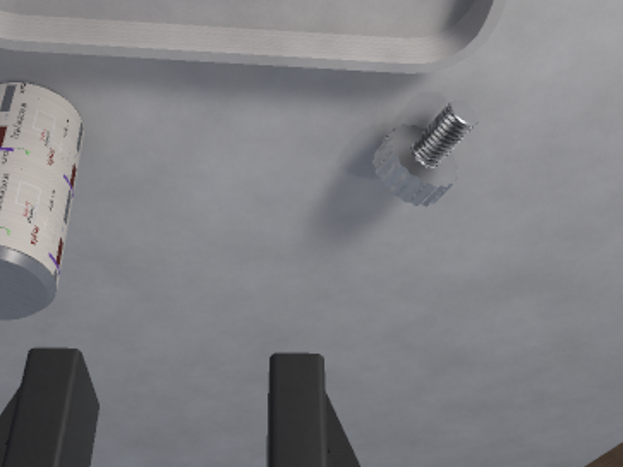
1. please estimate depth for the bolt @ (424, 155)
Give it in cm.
44.9 centimeters
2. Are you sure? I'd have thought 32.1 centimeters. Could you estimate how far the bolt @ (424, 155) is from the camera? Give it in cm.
44.9 centimeters
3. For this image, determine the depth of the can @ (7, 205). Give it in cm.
36.6 centimeters
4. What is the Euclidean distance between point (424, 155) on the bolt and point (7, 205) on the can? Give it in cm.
23.1 centimeters
